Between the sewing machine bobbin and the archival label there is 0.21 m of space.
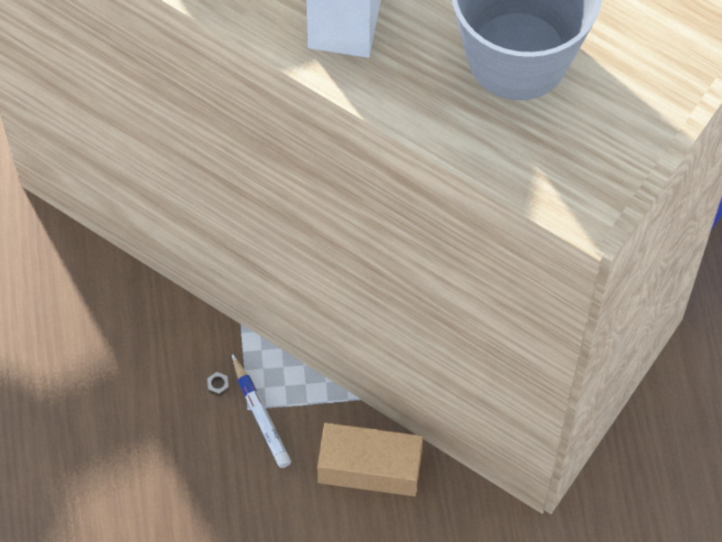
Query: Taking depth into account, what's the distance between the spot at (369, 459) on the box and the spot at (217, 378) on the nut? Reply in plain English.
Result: Straight line: 0.15 m.
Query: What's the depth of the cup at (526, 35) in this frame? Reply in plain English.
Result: 1.48 m or so.
